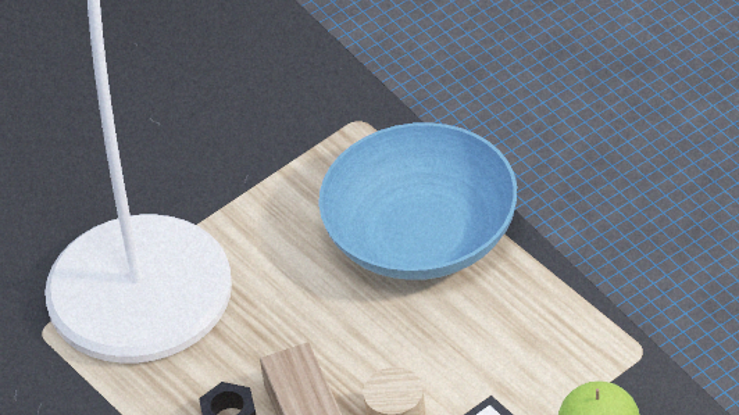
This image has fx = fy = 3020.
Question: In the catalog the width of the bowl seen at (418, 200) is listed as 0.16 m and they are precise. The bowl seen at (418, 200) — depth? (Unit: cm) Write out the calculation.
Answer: Physical span ~ 16.0 cm (as stated)
Endpoints: (320, 201), (516, 201)
Span in pixels = 516 - 320 = 196 px
Depth = focal length * physical span / span in pixels = 3020 * 16.0 / 196 = 246.5 cm
